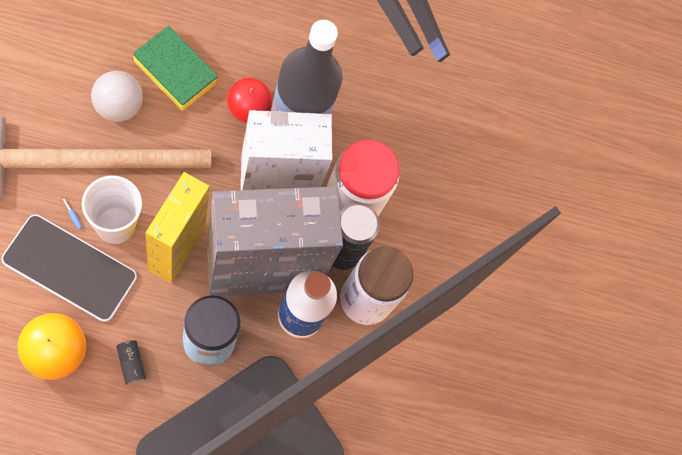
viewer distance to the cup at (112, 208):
141.8 centimeters
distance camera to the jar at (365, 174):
133.6 centimeters
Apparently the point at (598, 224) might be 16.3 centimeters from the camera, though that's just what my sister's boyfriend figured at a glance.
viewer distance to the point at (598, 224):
152.1 centimeters
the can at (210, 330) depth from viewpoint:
127.4 centimeters
